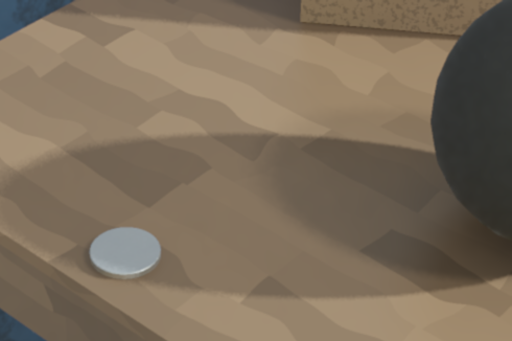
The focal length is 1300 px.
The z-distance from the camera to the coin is 13 inches.
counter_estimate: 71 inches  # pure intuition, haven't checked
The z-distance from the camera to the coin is 13 inches.
